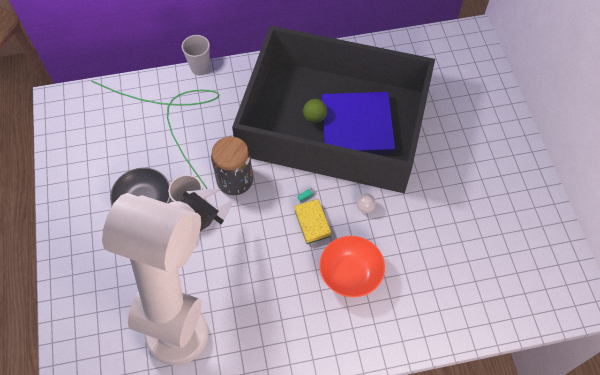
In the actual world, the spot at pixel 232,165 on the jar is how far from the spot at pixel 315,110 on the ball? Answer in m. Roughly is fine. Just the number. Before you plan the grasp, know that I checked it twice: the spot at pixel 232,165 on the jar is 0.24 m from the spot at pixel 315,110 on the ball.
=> 0.24
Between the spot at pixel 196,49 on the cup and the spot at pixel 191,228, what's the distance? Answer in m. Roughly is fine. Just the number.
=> 0.65
